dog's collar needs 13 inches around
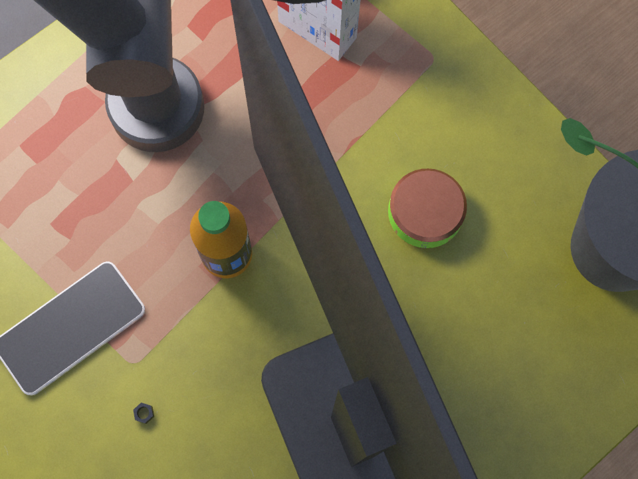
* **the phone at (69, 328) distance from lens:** 39.3 inches.
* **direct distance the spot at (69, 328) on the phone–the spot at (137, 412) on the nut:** 4.7 inches.
